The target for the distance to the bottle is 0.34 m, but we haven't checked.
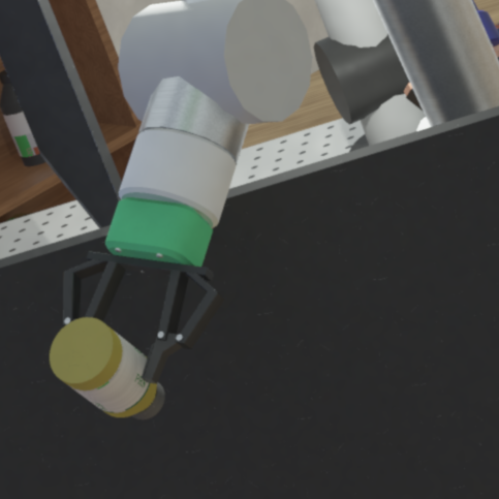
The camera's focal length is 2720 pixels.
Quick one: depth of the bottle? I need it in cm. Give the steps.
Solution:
True size: about 4.6 cm
Edges: (88, 399), (129, 344)
Size in the image = sqrt((129 - 88)^2 + (399 - 344)^2) = 69 px
Distance from the camera = focal length * true size / size in the image = 2720 * 4.6 / 69 = 181.3 cm
